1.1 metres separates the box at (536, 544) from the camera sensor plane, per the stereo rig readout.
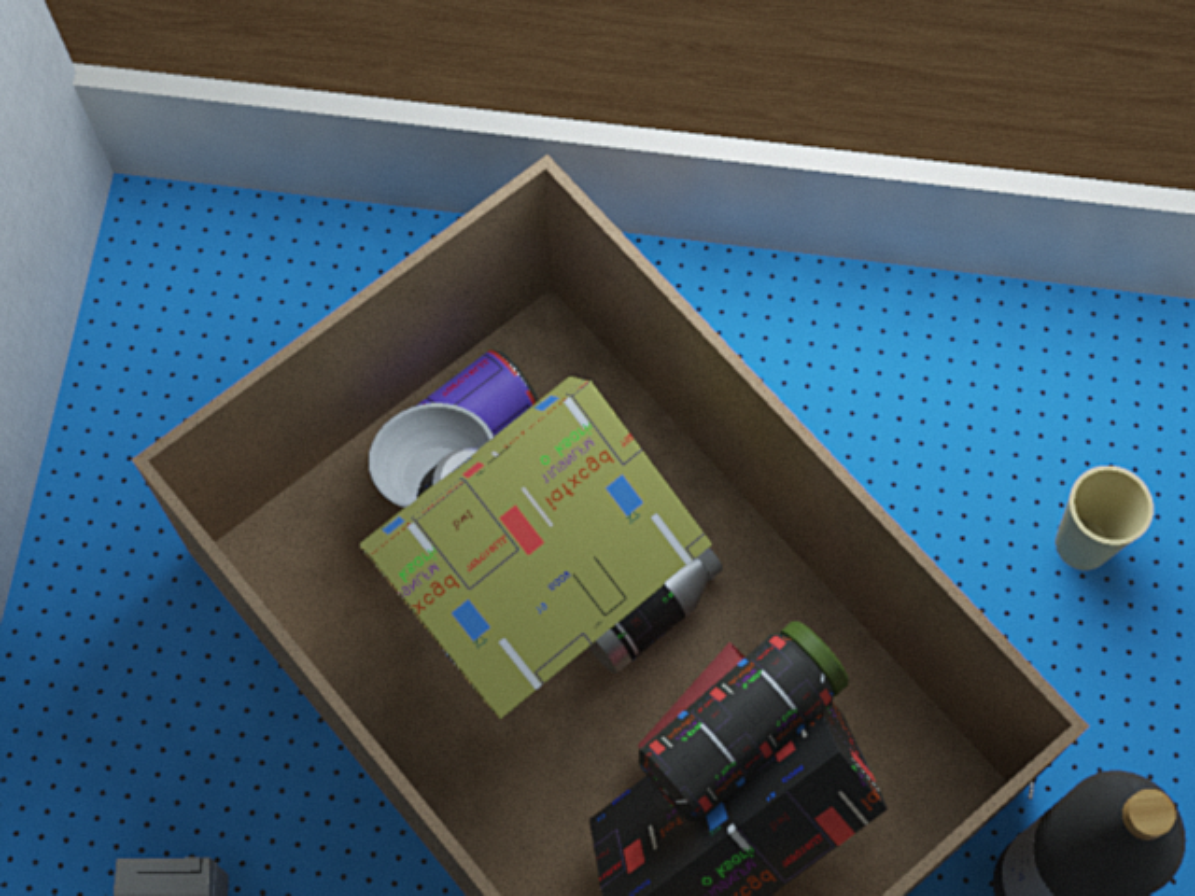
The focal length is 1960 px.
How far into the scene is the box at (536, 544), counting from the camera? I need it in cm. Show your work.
Distance ≈ 110.0 cm (given)
So the depth is 110.0 cm.
